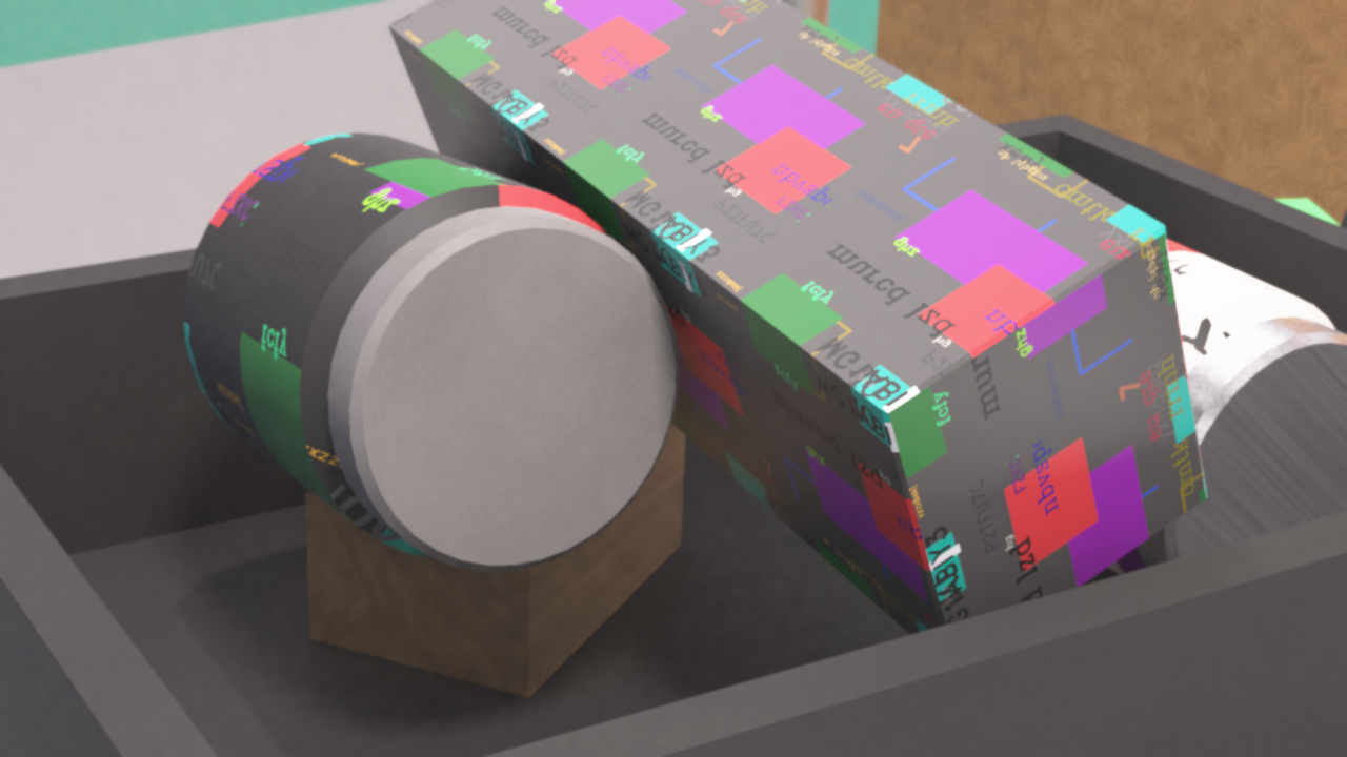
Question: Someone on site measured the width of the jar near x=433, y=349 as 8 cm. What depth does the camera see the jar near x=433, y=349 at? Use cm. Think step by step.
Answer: True size = 8.0 cm (given)
Opposite edges: (319, 495), (545, 193)
Apparent size = sqrt((545 - 319)^2 + (495 - 193)^2) = 377 px
Focal length ≈ 2290 px
Depth = focal length * true size / apparent size = 2290 * 8.0 / 377 = 48.6 cm
